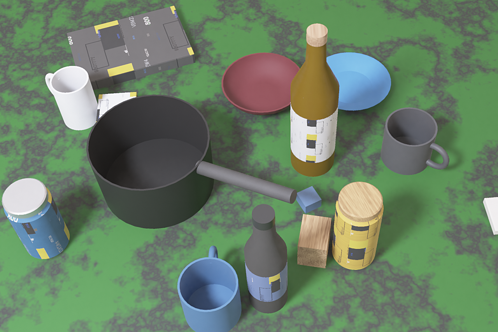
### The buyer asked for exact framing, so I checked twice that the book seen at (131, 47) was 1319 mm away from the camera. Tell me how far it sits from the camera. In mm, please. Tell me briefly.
1319 mm, as you mentioned.

